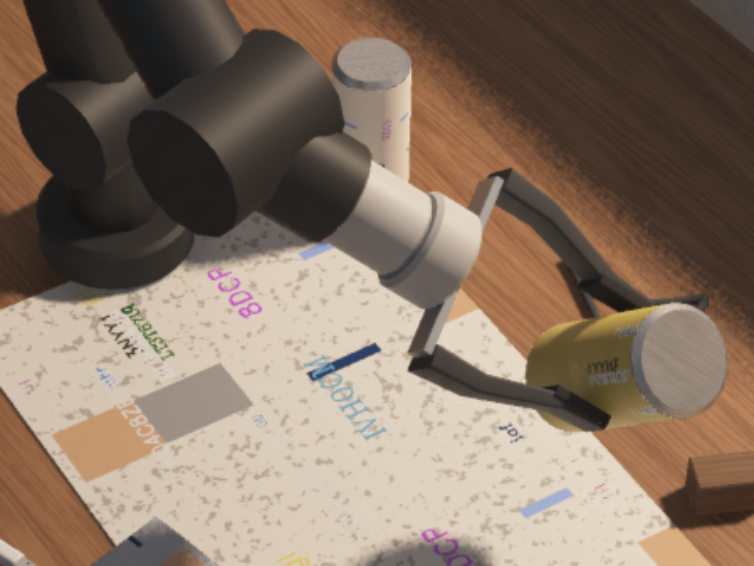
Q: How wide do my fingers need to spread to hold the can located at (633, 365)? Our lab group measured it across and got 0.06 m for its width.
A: 0.06 m
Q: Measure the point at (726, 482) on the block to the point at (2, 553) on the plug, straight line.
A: approximately 0.43 m
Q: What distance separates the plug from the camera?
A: approximately 1.71 m
